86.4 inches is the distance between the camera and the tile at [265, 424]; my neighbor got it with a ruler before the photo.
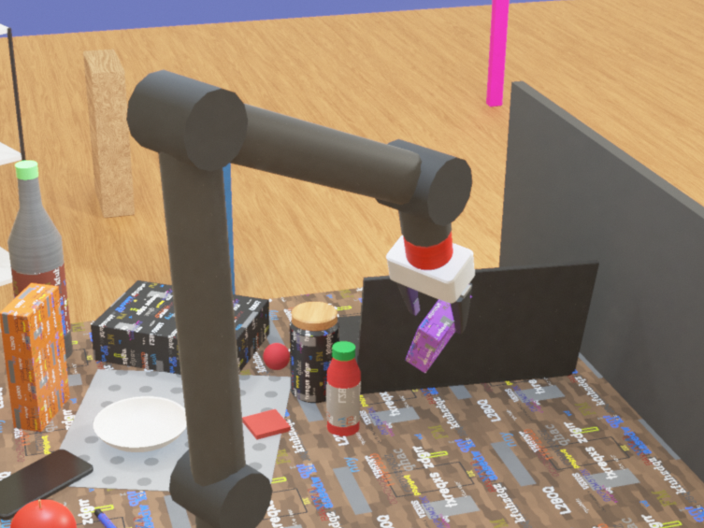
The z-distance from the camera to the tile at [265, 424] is 86.4 inches.
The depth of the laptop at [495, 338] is 90 inches.
